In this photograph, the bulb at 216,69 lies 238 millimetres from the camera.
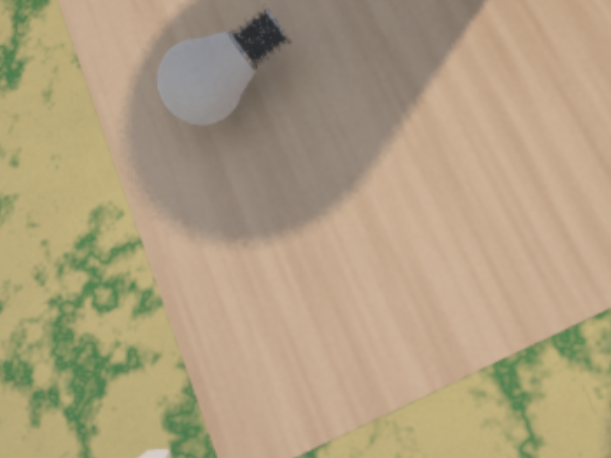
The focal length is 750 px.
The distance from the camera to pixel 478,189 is 220 millimetres.
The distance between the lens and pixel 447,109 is 231 millimetres.
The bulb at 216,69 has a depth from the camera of 238 millimetres.
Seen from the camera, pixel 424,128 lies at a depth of 232 millimetres.
